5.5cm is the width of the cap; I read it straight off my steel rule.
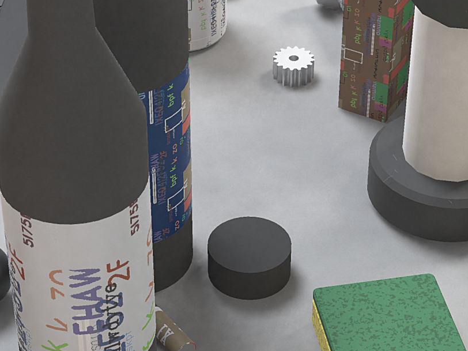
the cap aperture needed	5.5cm
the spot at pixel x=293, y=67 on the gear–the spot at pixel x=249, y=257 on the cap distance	23.2cm
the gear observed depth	120.3cm
